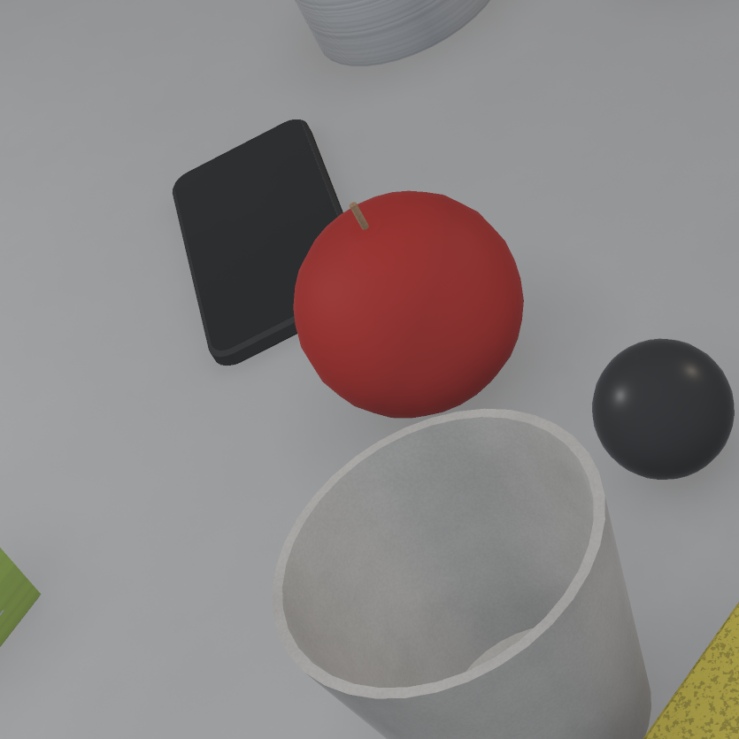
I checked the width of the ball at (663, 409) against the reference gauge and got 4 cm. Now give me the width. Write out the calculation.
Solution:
True size ≈ 4.0 cm (as stated)
So the width is 4.0 cm.
